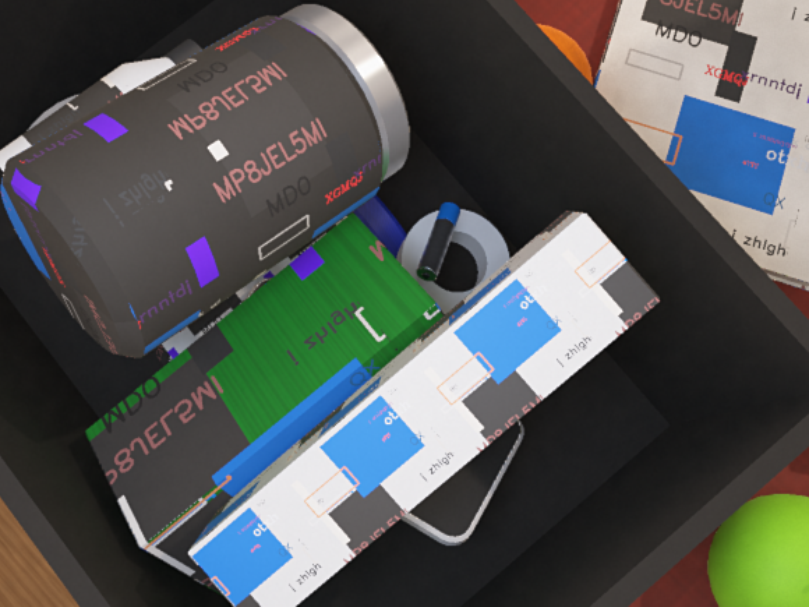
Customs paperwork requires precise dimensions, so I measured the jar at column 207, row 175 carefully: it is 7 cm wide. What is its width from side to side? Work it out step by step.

Physical size ≈ 7.0 cm (given)
No estimate is needed, so the answer is 7.0 cm.
